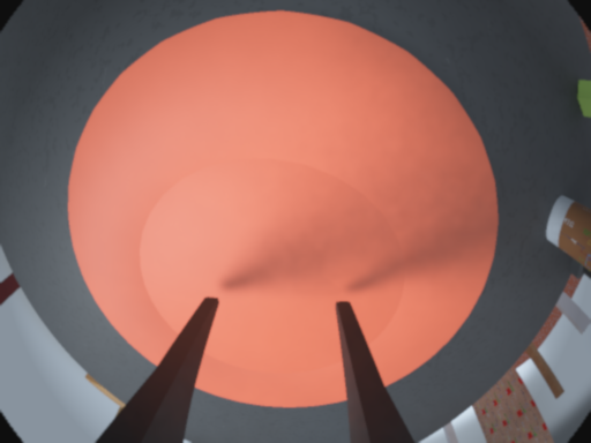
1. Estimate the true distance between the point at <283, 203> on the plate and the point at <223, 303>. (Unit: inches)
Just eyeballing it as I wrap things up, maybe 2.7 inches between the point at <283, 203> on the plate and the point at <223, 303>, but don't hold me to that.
Around 2.6 inches, point to point.
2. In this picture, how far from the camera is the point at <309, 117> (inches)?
It's about 2.7 inches away.
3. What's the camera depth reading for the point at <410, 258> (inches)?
3.8 inches or so.
